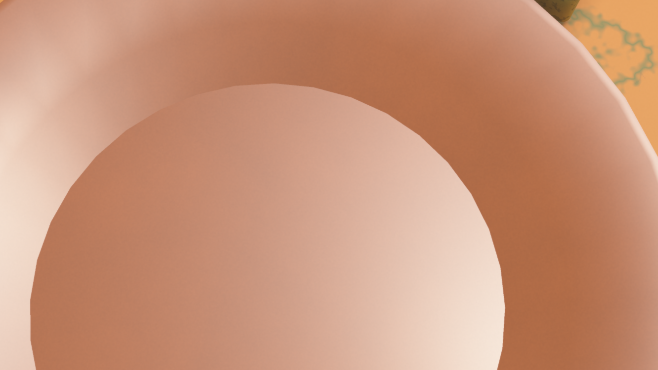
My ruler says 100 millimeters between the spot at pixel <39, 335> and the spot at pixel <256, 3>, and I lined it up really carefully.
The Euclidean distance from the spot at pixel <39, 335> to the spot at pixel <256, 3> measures 100 millimeters.
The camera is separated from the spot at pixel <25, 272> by 341 millimeters.
